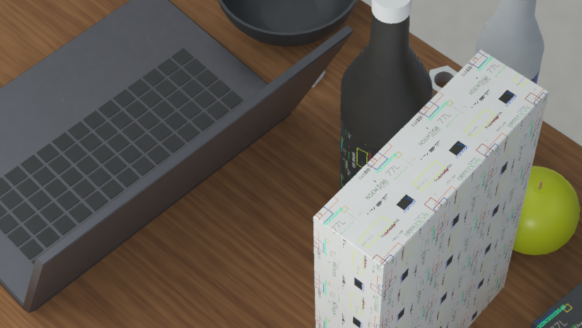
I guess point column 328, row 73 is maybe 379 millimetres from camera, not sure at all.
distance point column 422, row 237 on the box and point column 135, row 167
approx 432 millimetres
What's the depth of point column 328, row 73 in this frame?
Its depth is about 1303 millimetres.
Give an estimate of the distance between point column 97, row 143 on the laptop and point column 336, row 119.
It's about 236 millimetres.
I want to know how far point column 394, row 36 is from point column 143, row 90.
They're about 376 millimetres apart.
